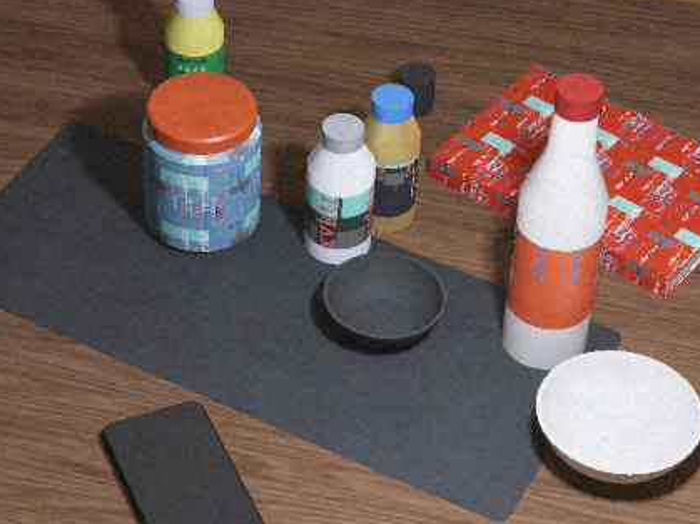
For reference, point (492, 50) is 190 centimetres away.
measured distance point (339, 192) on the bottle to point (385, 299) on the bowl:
9 centimetres
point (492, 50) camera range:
190 centimetres
